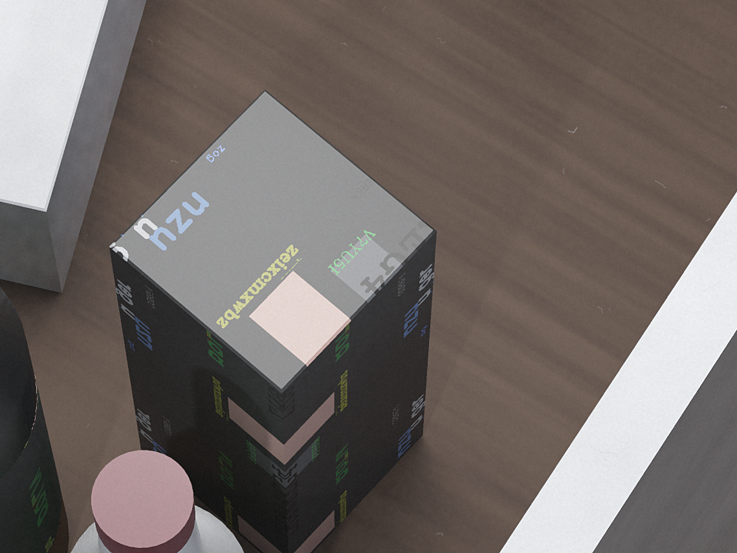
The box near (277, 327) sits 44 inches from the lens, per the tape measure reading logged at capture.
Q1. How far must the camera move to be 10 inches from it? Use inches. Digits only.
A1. 34

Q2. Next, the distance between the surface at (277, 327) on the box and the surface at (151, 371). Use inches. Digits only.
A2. 4.1

